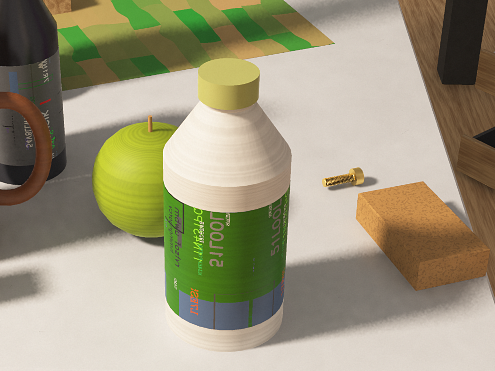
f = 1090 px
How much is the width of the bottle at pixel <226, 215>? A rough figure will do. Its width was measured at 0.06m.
0.06m.
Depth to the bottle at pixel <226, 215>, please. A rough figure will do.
0.51m.
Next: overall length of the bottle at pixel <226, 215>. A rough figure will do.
0.15m.
